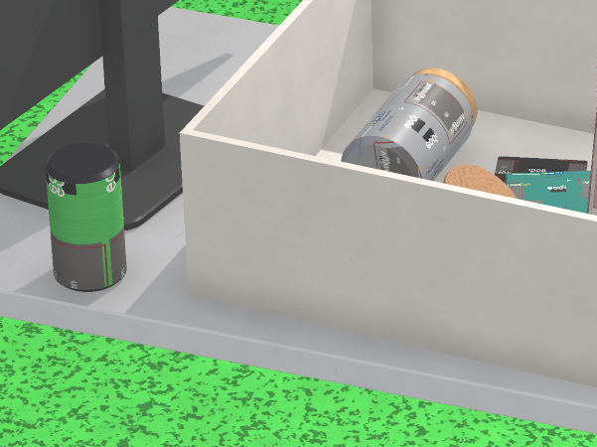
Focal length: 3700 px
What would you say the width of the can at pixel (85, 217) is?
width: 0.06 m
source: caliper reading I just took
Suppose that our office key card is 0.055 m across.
0.06 m

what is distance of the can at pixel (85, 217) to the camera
The depth is 3.07 m.

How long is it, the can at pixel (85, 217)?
It's 0.13 m long.

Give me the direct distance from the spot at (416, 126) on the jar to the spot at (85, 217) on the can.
I get 0.31 m.

